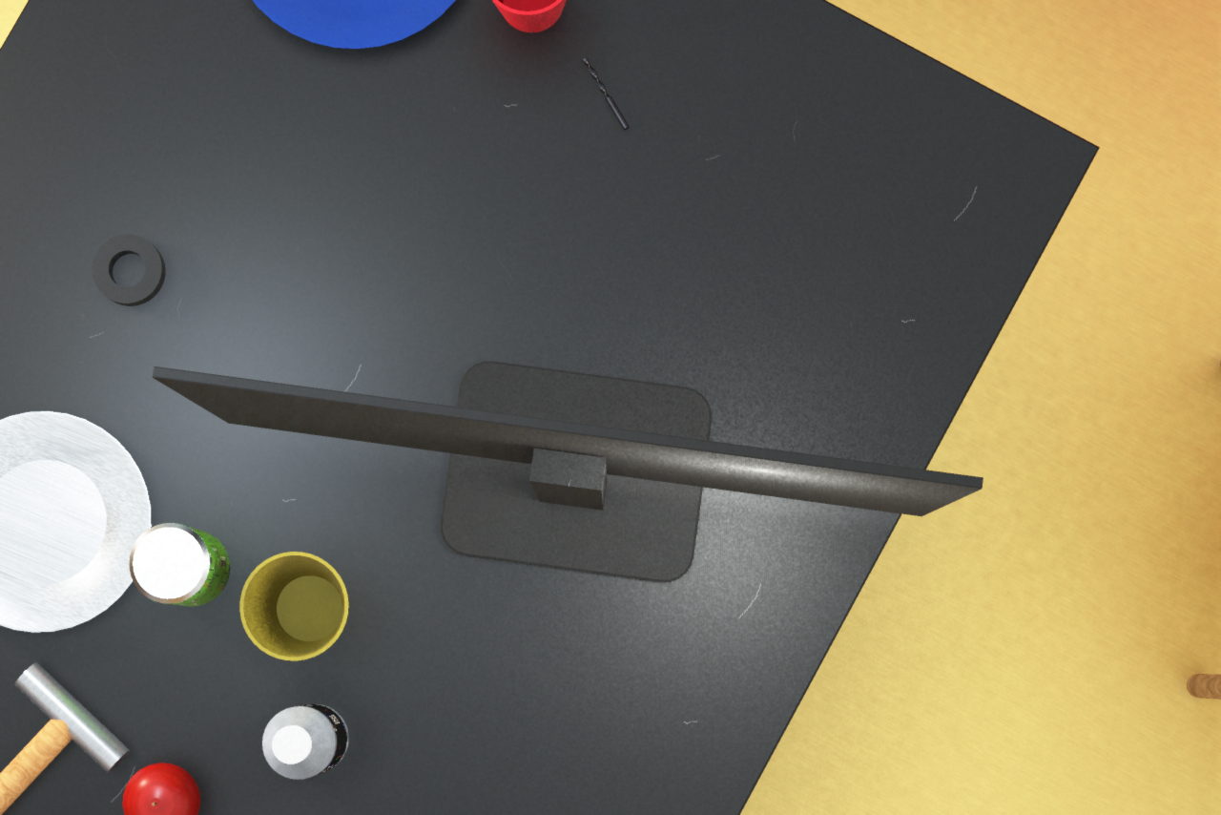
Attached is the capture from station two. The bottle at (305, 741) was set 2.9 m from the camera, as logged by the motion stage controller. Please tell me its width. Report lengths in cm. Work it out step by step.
Depth ≈ 290.0 cm (from the question)
Endpoints: (296, 706), (314, 775)
Apparent span = √((314 - 296)² + (775 - 706)²) = 71 px
Focal length ≈ 2610 px
True span = depth · apparent span / focal length = 290.0 · 71 / 2610 = 7.9 cm
